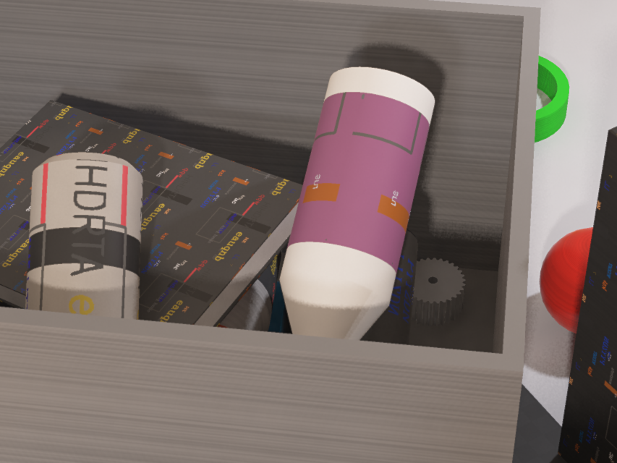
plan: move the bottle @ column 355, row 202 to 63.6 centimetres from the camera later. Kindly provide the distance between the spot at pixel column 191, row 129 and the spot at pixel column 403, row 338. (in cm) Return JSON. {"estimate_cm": 25.1}
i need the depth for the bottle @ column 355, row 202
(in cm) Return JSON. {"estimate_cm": 78}
